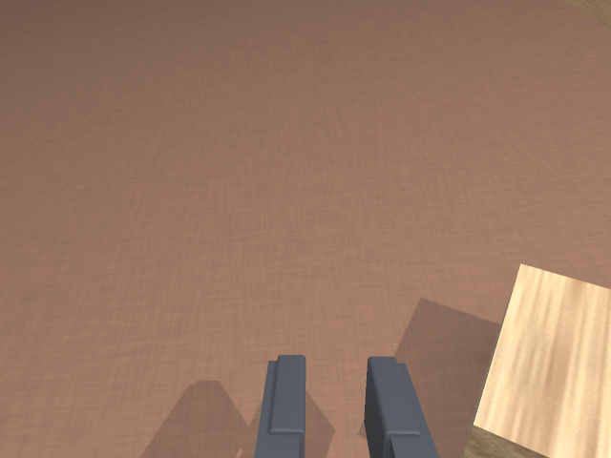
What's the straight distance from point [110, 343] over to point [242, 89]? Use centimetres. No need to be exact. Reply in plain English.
Taking depth into account, point [110, 343] and point [242, 89] are 26 cm apart.

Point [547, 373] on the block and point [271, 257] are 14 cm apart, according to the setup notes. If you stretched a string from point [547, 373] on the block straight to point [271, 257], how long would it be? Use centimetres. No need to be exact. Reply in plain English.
As the crow flies, point [547, 373] on the block to point [271, 257] is 14 cm.

